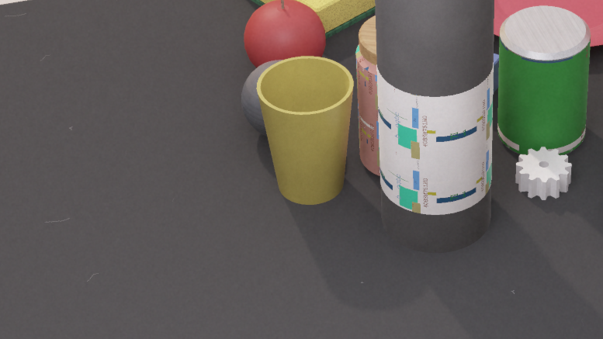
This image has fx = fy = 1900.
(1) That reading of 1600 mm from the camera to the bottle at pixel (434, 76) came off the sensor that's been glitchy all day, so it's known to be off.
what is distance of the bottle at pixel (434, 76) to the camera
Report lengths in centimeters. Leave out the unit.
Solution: 139
